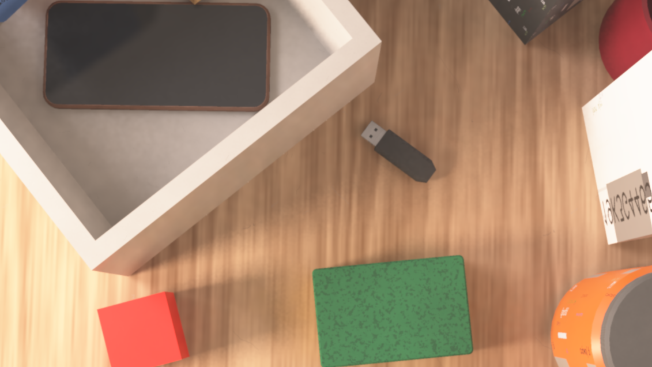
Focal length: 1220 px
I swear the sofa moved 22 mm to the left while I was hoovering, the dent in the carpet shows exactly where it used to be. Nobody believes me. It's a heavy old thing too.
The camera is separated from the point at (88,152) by 782 mm.
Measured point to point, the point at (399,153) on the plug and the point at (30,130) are 230 mm apart.
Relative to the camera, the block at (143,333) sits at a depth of 732 mm.
